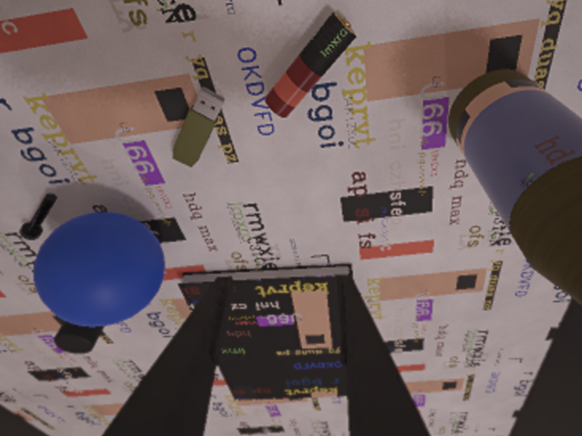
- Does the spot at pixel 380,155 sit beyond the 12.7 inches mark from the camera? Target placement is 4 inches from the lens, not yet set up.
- Nope
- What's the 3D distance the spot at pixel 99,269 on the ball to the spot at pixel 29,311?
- 6.8 inches
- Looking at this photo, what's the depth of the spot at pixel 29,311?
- 12.5 inches
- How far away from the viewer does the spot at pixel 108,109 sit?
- 7.8 inches
